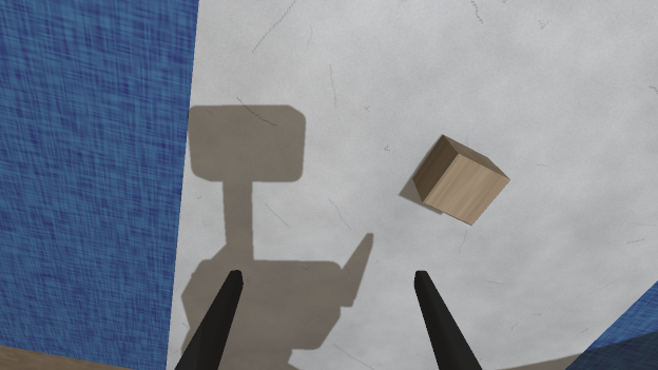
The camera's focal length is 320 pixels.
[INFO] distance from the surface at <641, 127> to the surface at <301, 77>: 16.7 centimetres
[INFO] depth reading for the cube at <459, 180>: 14.5 centimetres
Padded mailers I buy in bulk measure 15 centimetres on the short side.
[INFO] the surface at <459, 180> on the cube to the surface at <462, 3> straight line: 7.5 centimetres
